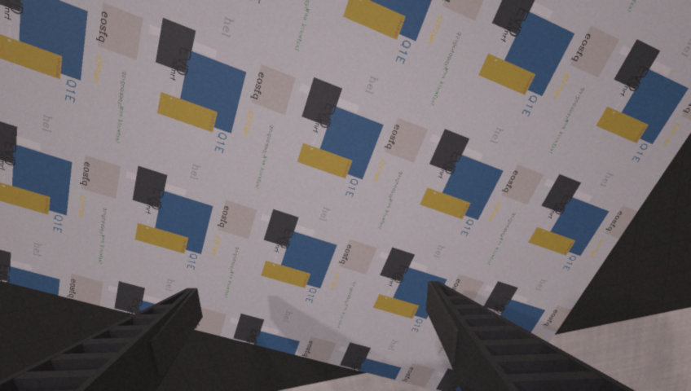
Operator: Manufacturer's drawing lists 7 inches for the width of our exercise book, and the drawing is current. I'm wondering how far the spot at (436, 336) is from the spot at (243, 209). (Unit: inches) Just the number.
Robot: 4
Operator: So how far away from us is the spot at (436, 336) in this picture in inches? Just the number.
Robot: 5
